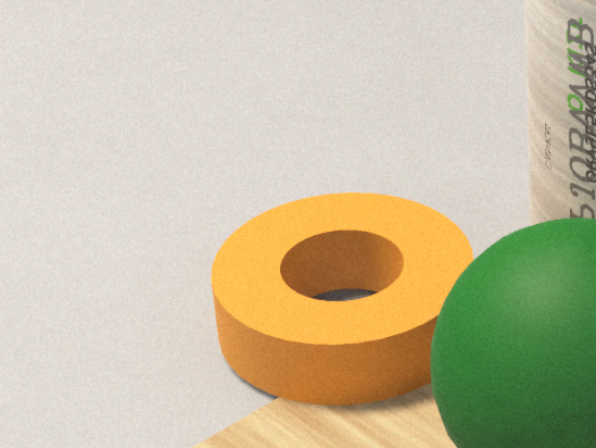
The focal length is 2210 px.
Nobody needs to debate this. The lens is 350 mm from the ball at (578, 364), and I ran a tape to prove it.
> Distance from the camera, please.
350 mm
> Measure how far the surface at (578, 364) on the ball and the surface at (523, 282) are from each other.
About 17 mm
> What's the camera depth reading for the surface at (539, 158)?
About 402 mm
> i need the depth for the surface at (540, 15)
About 383 mm
